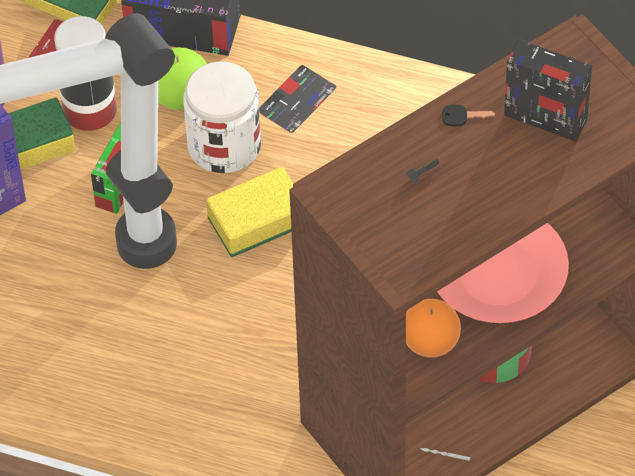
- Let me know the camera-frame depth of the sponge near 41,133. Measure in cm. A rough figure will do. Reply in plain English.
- The camera sees the sponge near 41,133 at a depth of 364 centimeters.
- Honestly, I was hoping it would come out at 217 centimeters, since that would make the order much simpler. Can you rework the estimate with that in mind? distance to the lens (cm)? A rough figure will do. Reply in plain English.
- The sponge near 41,133 sits 364 centimeters from the camera.
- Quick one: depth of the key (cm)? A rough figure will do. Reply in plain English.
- The key is at a depth of 314 centimeters.
